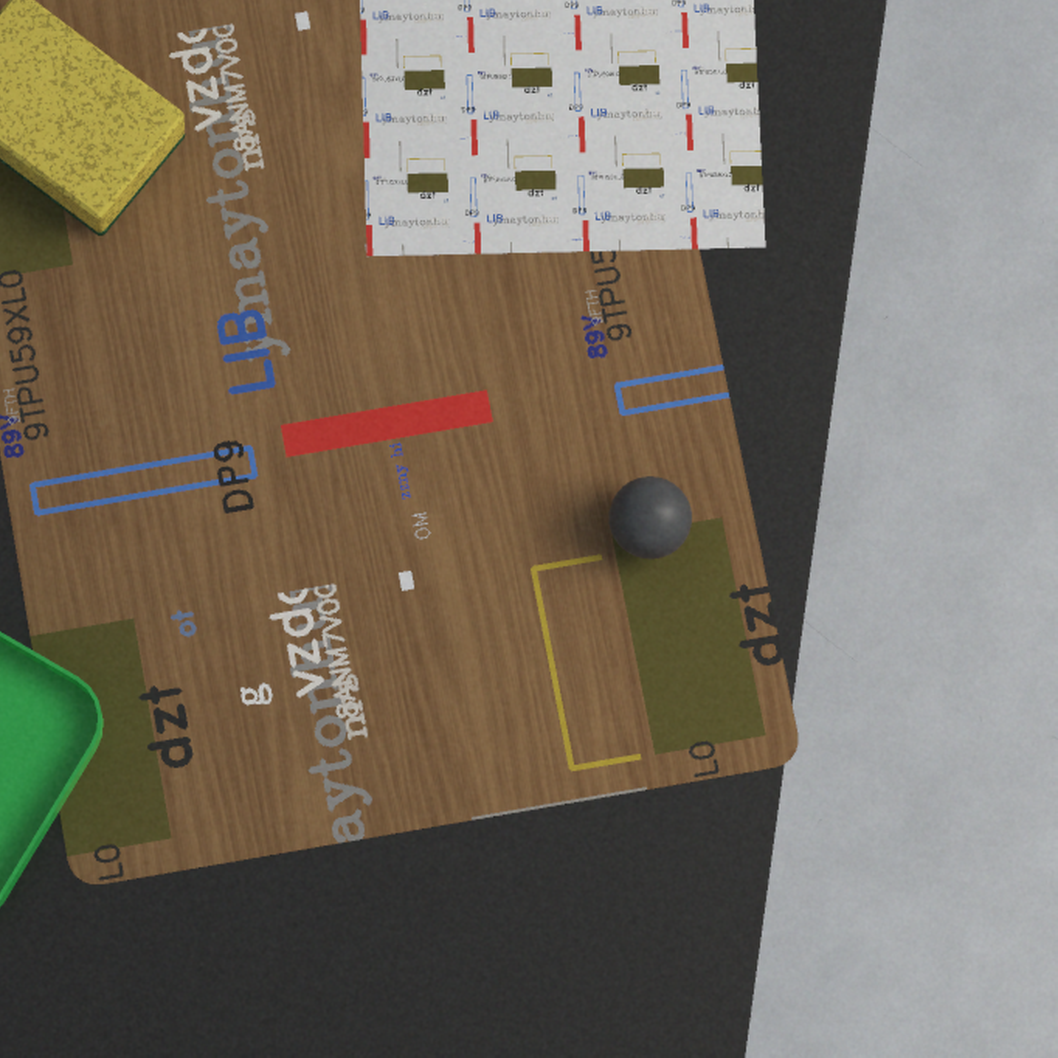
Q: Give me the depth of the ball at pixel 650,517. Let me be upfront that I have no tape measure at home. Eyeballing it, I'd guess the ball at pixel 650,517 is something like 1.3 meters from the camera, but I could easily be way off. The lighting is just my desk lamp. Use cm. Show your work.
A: Actual span ≈ 4.2 cm
Edge pixels: (608, 517), (691, 517)
Apparent span = 691 - 608 = 83 px
Focal length ≈ 4880 px
Depth = focal length × actual span / apparent span = 4880 × 4.2 / 83 = 246.9 cm
